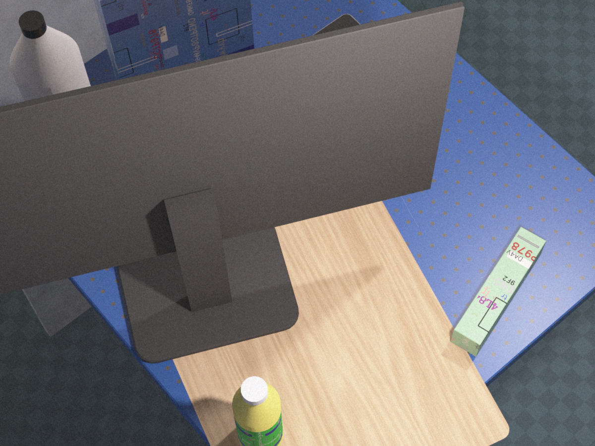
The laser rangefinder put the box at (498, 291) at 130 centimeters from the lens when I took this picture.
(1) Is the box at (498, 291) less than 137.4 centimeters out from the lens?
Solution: yes
